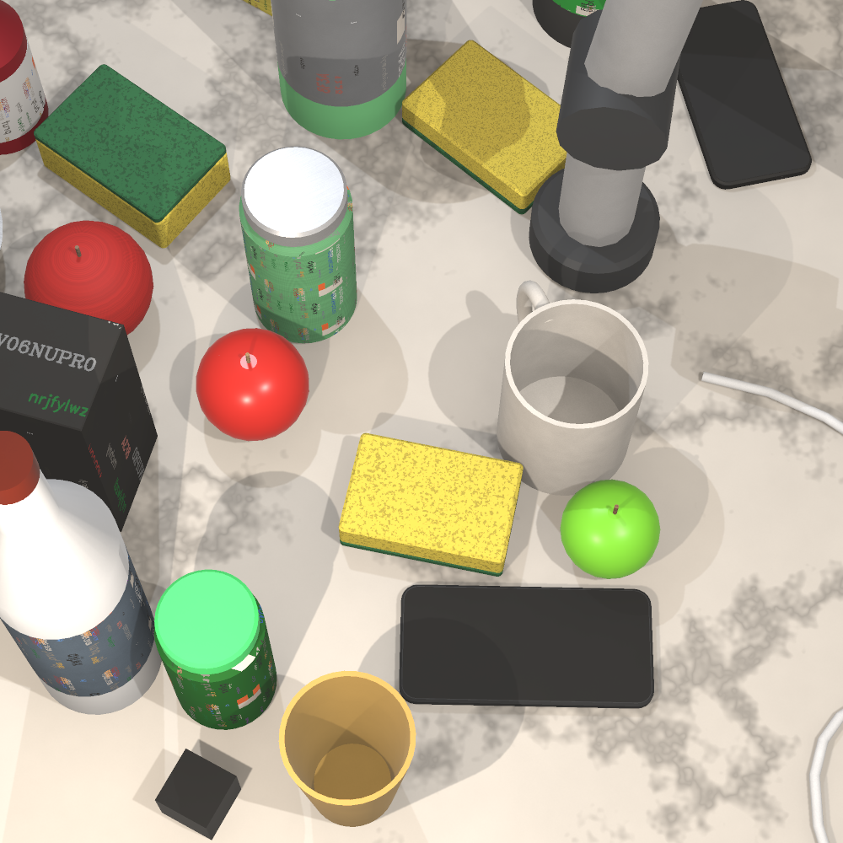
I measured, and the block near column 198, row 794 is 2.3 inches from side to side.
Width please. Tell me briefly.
2.3 inches wide.
